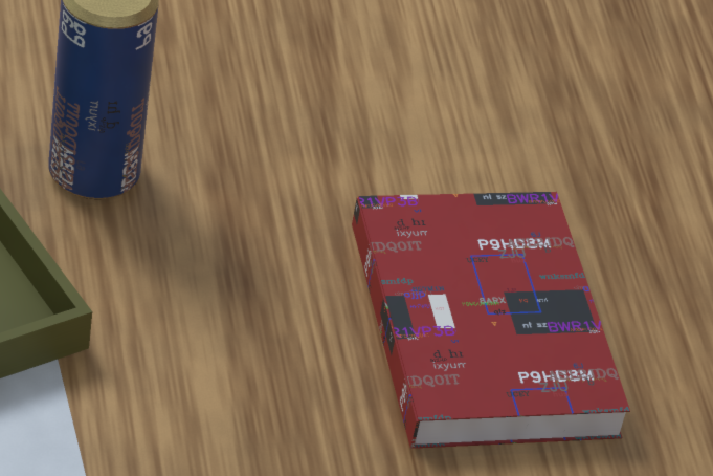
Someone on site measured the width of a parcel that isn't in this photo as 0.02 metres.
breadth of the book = 0.13 metres.
